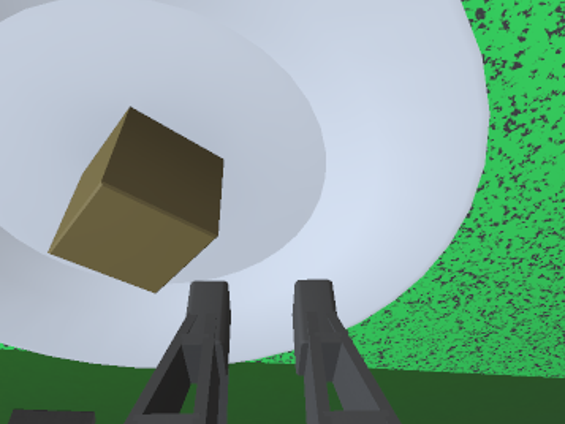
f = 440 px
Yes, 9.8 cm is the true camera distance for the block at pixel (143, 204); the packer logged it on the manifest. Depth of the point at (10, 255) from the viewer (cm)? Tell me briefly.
Depth: 15.2 cm.
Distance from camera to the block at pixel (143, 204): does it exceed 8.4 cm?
Yes.
